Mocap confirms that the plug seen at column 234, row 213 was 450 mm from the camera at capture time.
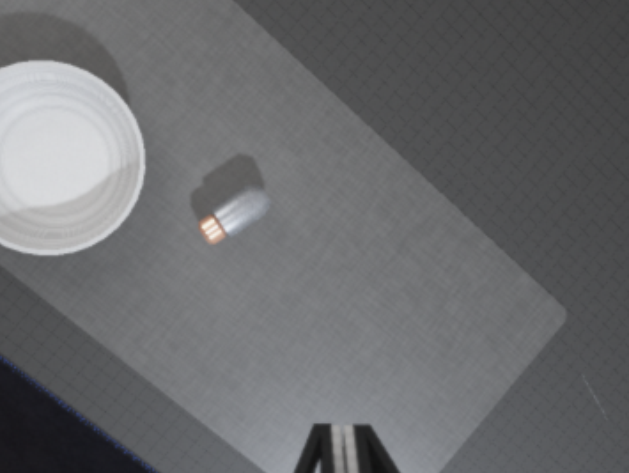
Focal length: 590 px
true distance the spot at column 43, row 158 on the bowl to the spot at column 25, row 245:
70 mm.
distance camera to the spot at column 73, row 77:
425 mm.
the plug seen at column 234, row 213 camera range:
450 mm.
